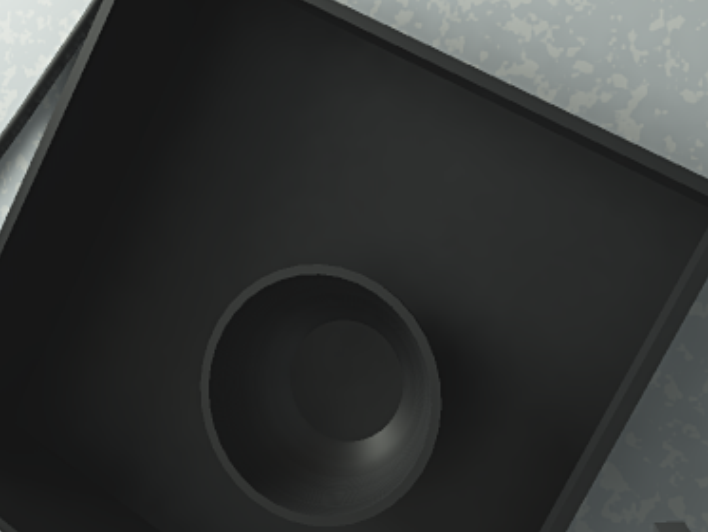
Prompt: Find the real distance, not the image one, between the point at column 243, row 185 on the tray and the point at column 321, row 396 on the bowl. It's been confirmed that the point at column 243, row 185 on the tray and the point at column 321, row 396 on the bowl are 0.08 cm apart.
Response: That 0.08 cm doesn't fit this picture. I'd estimate 0.08 m.

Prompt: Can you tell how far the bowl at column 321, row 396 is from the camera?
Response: ~0.287 m

